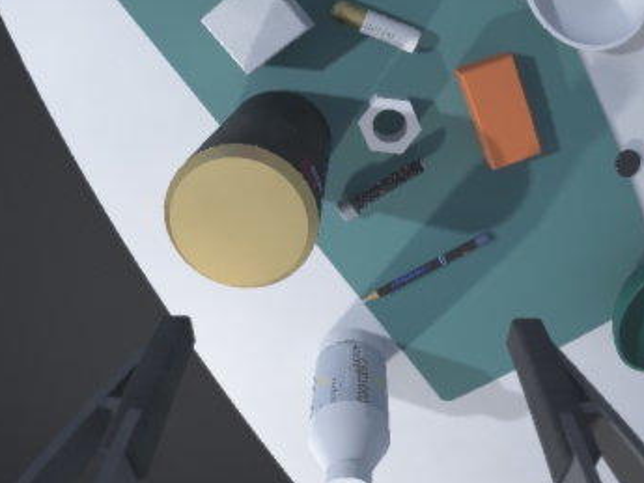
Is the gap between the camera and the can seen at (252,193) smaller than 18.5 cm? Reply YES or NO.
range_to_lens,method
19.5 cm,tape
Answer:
NO
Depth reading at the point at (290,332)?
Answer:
38 cm
